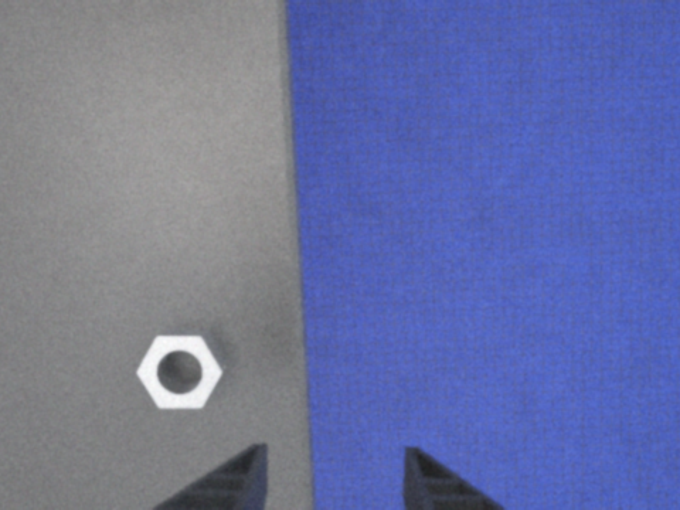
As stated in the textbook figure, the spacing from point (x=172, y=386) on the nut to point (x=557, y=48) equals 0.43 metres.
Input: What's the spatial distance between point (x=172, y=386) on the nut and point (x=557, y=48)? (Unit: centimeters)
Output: 43
